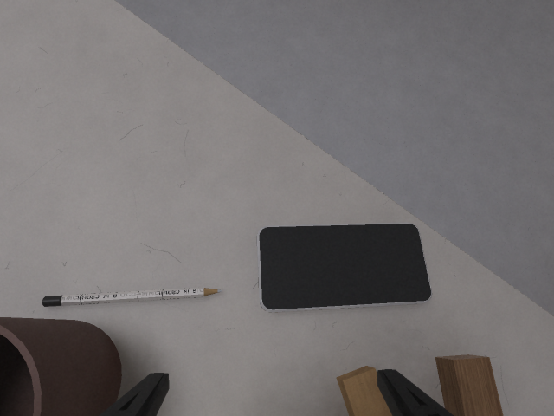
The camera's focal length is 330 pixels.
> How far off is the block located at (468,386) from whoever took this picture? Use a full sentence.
The depth of the block located at (468,386) is 0.259 m.
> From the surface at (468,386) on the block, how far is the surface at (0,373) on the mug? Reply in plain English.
Straight-line distance, the surface at (468,386) on the block to the surface at (0,373) on the mug: 0.352 m.
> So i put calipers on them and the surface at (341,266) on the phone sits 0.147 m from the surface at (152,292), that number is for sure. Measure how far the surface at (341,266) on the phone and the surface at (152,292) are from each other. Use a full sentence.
In the real scene, the surface at (341,266) on the phone and the surface at (152,292) are separated by 0.147 m, point to point.
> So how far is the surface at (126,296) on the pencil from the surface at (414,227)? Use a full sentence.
The segment joining the surface at (126,296) on the pencil and the surface at (414,227) has a length of 0.239 m.
